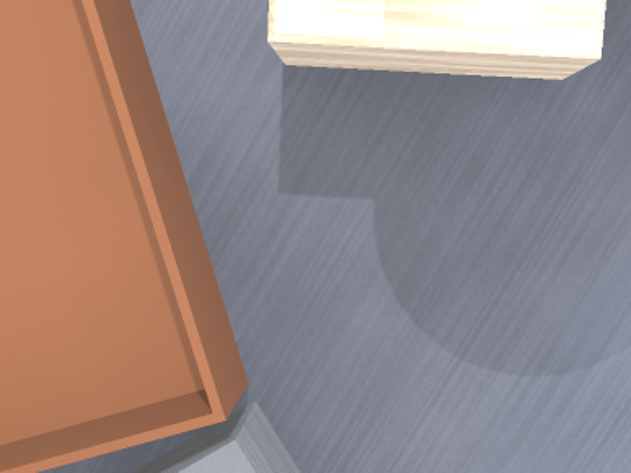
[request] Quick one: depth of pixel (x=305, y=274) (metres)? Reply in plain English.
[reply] Measured from the camera, pixel (x=305, y=274) is 0.196 m away.
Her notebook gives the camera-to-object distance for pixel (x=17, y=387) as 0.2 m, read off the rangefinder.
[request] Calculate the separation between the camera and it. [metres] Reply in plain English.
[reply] The camera is separated from pixel (x=17, y=387) by 0.2 m.
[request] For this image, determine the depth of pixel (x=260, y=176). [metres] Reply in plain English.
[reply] Pixel (x=260, y=176) has a depth from the camera of 0.195 m.
